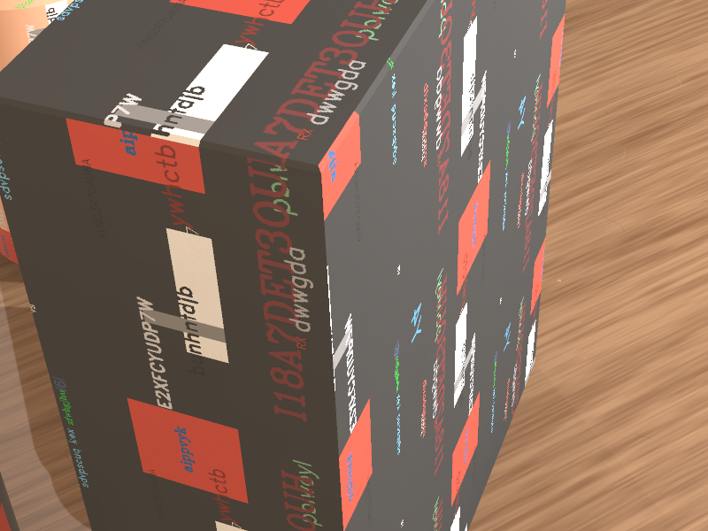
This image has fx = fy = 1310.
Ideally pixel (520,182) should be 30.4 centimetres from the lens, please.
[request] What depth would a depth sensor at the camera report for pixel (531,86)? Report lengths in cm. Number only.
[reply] 33.9
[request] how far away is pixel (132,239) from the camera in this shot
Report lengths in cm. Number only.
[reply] 22.7
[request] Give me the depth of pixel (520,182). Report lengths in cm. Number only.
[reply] 35.5
